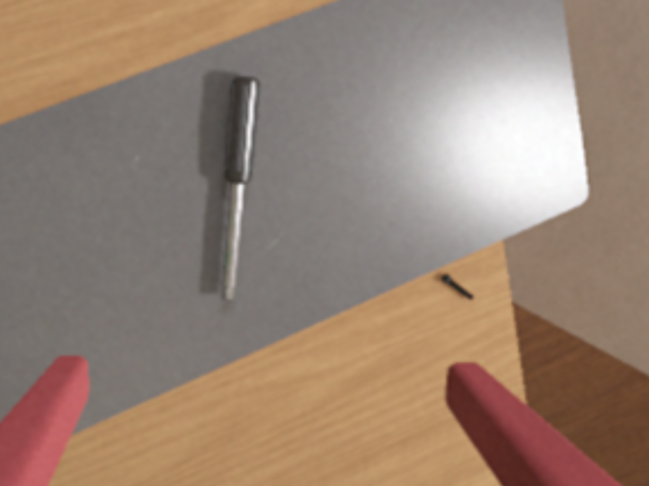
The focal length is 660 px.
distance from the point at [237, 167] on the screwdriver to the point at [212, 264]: 77 mm
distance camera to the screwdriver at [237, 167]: 431 mm
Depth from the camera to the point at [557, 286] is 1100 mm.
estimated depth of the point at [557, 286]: 1100 mm
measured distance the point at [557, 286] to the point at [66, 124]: 880 mm
